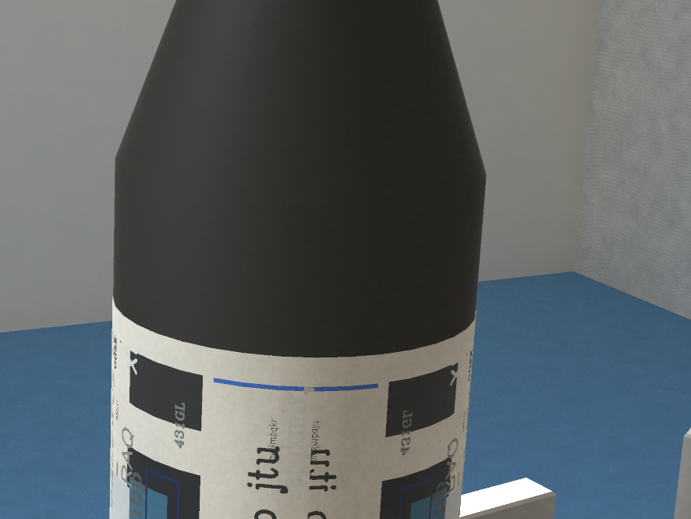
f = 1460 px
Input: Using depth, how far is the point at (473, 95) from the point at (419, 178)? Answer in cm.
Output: 418.7 centimeters
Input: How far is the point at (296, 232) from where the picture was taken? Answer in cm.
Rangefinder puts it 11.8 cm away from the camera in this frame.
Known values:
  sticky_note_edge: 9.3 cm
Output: 11.8 centimeters
